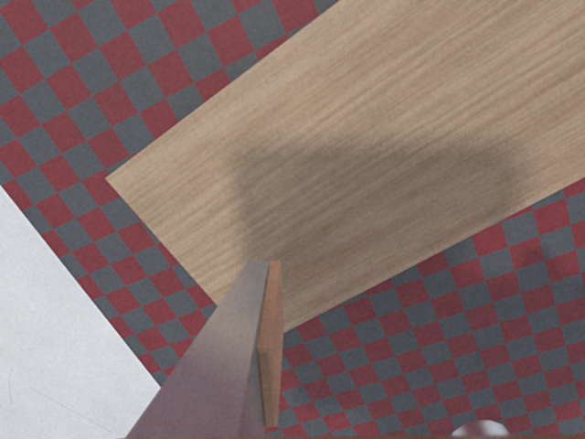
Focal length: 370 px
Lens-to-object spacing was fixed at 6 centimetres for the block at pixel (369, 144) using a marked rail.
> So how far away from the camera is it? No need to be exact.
6 centimetres
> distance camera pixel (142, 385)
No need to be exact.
13 centimetres
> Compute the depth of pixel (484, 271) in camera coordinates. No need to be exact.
10 centimetres
